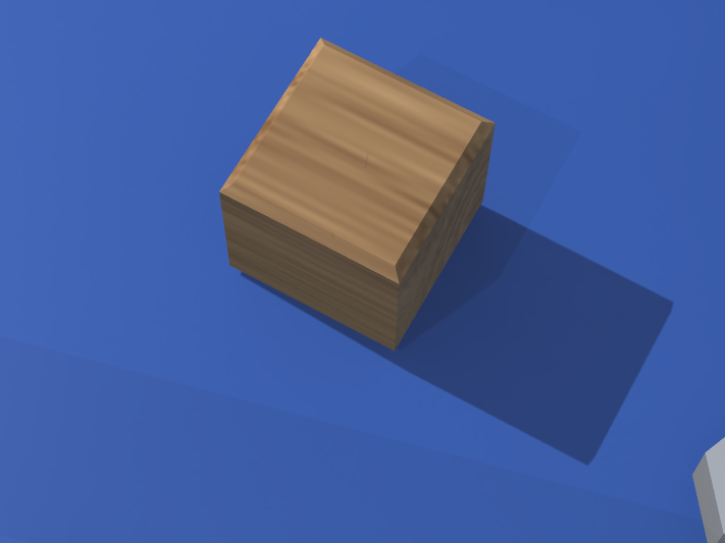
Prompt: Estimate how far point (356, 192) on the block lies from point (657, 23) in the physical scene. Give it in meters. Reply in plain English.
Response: Point (356, 192) on the block and point (657, 23) are 0.068 m apart.

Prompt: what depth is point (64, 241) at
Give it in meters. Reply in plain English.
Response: Relative to the camera, point (64, 241) sits at a depth of 0.265 m.

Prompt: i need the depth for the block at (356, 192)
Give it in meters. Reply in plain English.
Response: The distance between the lens and the block at (356, 192) is 0.239 m.

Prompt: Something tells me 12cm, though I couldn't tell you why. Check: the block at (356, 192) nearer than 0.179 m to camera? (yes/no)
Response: no

